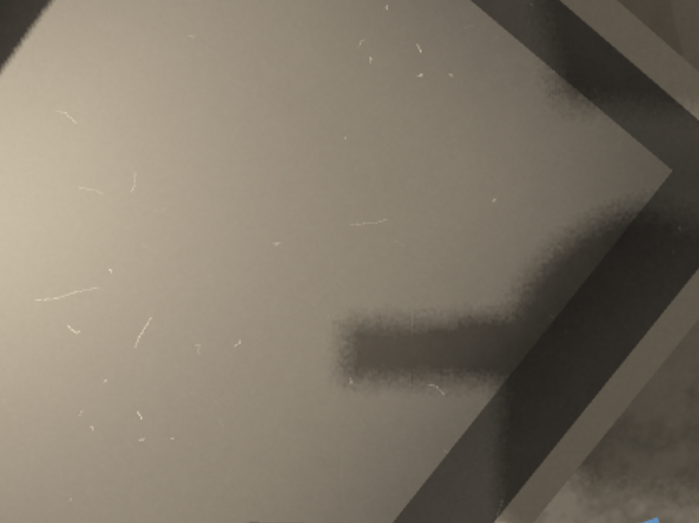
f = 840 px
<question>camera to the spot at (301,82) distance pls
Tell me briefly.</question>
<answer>Relative to the camera, the spot at (301,82) sits at a depth of 21.2 cm.</answer>
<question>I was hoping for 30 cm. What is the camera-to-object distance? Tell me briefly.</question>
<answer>Along the camera's viewing axis, the spot at (301,82) is 21.2 cm out.</answer>
